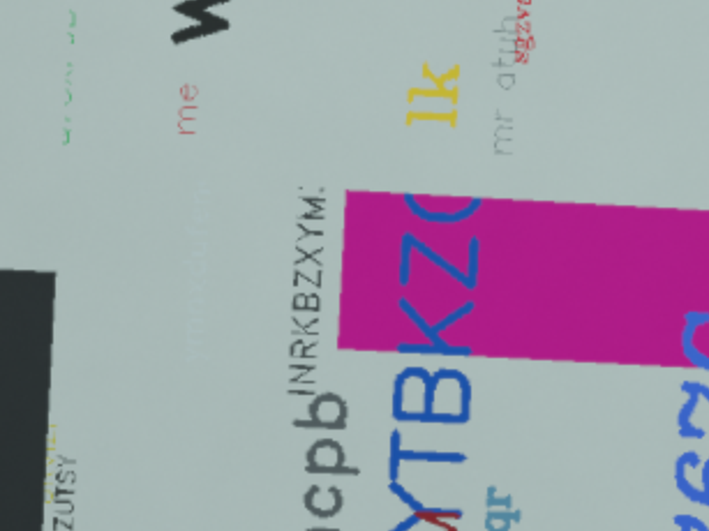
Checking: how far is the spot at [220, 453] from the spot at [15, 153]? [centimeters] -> 5.3 cm
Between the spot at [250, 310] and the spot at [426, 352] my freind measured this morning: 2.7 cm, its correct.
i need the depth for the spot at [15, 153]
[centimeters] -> 19.6 cm
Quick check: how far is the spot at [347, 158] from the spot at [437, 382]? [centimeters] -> 3.6 cm
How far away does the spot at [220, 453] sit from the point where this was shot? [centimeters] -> 19.6 cm
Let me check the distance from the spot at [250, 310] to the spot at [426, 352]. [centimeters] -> 2.7 cm
